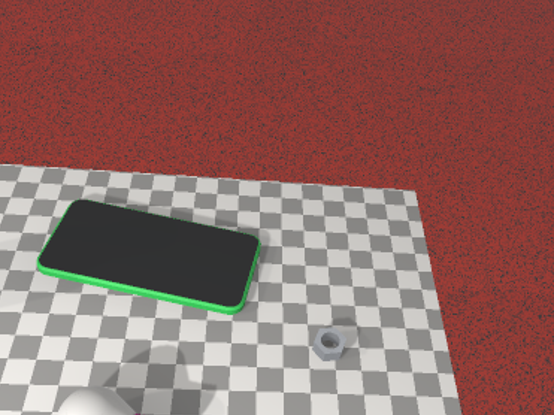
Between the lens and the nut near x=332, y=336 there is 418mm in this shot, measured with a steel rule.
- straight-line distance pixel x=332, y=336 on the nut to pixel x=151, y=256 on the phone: 140mm
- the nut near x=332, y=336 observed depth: 418mm
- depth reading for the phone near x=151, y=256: 449mm
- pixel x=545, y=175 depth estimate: 1913mm
